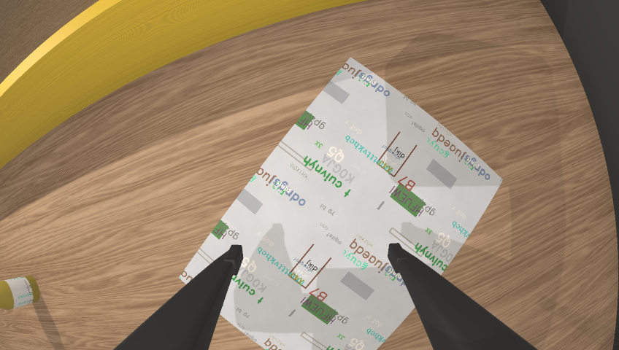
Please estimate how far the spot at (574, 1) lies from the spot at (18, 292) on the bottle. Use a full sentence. From the spot at (18, 292) on the bottle to the spot at (574, 1) it is 88 centimeters.
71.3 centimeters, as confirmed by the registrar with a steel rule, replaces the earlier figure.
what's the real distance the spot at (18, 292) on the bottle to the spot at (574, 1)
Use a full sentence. In the real scene, the spot at (18, 292) on the bottle and the spot at (574, 1) are separated by 71.3 centimeters, point to point.
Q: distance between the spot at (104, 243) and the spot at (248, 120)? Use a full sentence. Going straight from the spot at (104, 243) to the spot at (248, 120) covers 19 centimeters.
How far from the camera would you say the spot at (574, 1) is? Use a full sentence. The spot at (574, 1) sits 17.3 centimeters from the camera.
